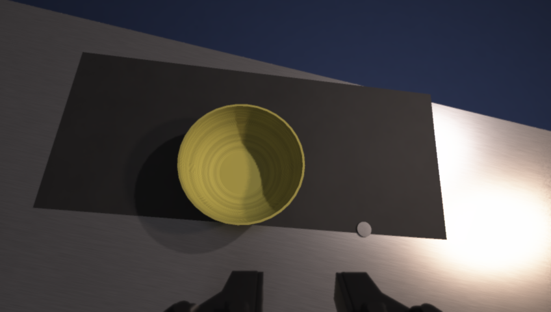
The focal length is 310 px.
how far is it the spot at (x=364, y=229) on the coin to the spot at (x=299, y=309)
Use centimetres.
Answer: The Euclidean distance from the spot at (x=364, y=229) on the coin to the spot at (x=299, y=309) measures 15.3 centimetres.
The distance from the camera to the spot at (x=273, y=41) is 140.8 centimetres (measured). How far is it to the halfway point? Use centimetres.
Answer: That would be 70.4 centimetres.
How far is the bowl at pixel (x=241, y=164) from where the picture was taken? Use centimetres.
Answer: Along the camera's viewing axis, the bowl at pixel (x=241, y=164) is 49.2 centimetres out.
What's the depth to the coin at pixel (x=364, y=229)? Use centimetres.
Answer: The range from the camera to the coin at pixel (x=364, y=229) is 48.4 centimetres.
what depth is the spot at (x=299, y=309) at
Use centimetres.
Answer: The camera sees the spot at (x=299, y=309) at a depth of 43.9 centimetres.
